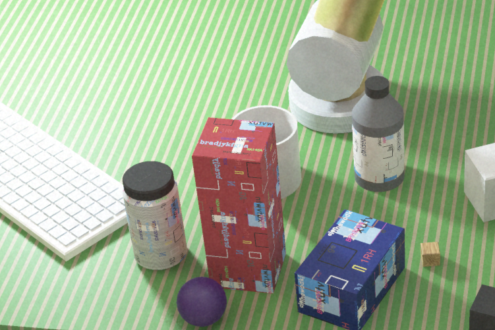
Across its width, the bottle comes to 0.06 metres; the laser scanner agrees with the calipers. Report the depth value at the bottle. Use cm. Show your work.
True size = 6.0 cm (from the question)
Edge pixels: (353, 134), (403, 133)
Size in pixels = √((403 − 353)² + (134 − 133)²) = 50 px
Focal length ≈ 1390 px
Depth = focal length × true size ÷ size in pixels = 1390 × 6.0 ÷ 50 = 166.8 cm
